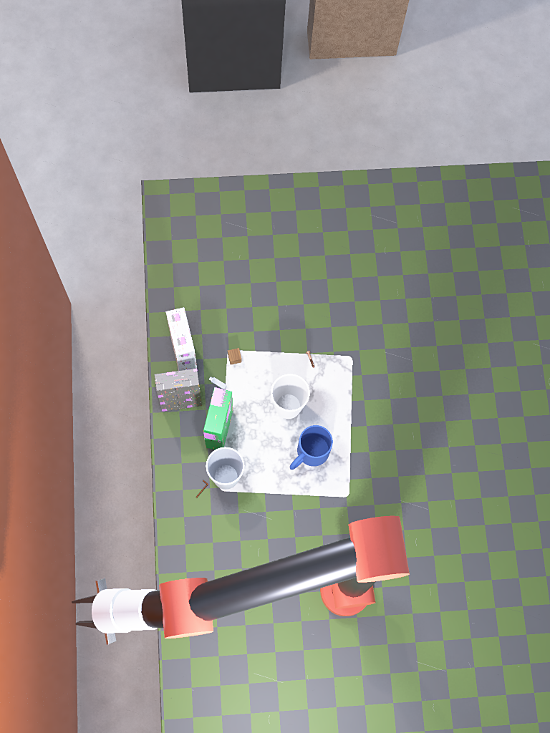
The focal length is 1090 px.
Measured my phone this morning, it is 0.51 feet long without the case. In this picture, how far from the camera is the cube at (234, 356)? 7.7 feet
